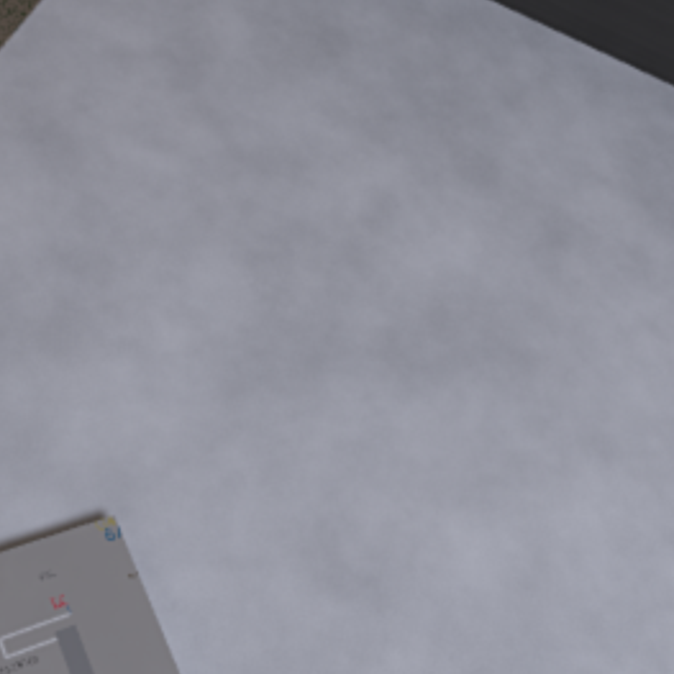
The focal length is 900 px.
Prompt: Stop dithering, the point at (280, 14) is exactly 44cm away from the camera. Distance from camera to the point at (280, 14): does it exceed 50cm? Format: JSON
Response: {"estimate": false}

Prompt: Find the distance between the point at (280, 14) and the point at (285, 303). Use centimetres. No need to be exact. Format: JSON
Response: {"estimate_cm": 16}

